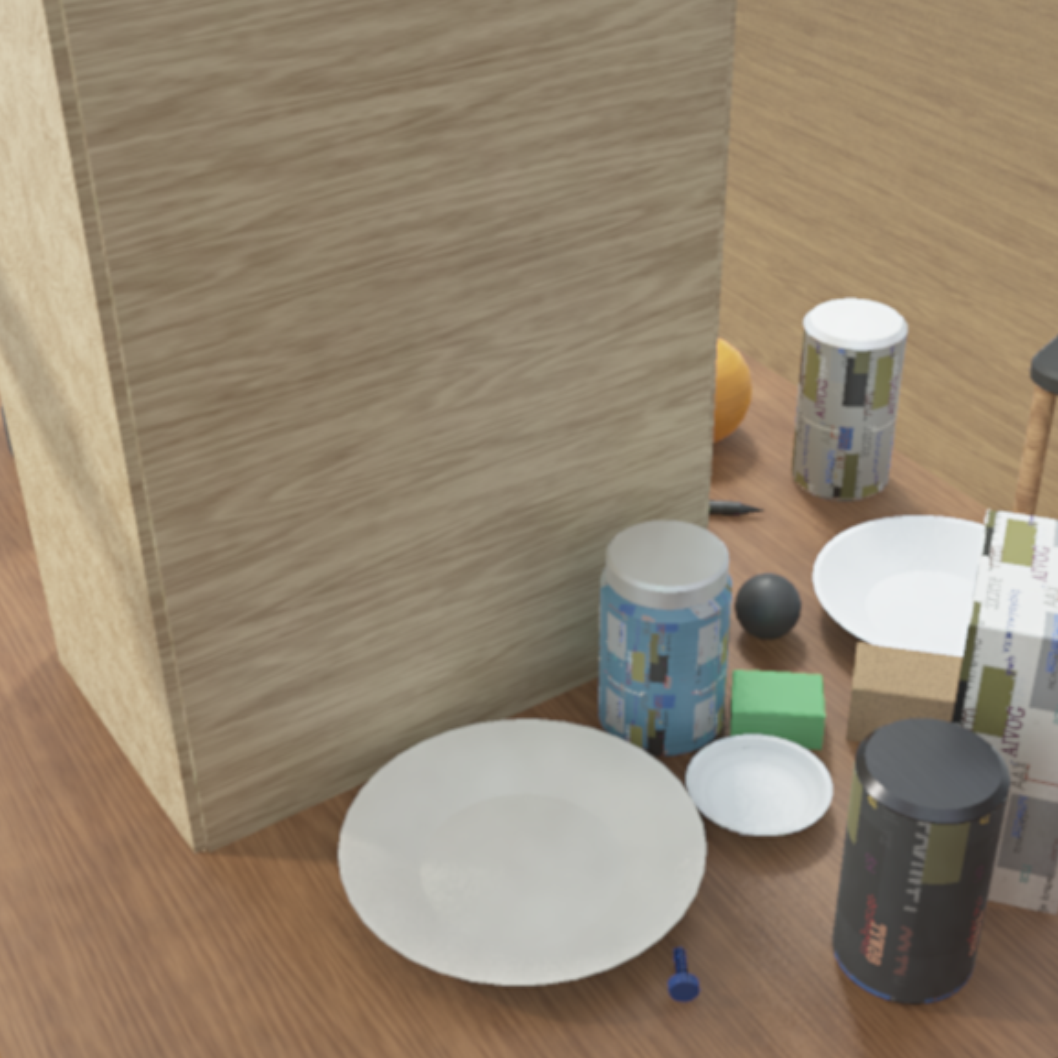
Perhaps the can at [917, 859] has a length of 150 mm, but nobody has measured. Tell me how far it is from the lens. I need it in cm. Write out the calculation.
True size ≈ 13.1 cm
Edge pixels: (887, 998), (942, 722)
Apparent size = √((942 - 887)² + (998 - 722)²) = 281 px
Focal length ≈ 1630 px
Depth = focal length × true size / apparent size = 1630 × 13.1 / 281 = 76.0 cm
